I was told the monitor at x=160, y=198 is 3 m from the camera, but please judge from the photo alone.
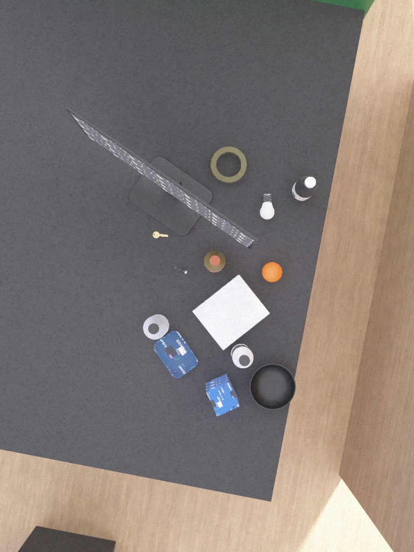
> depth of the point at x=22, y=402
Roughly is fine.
2.4 m.
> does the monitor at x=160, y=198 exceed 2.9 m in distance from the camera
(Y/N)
N.
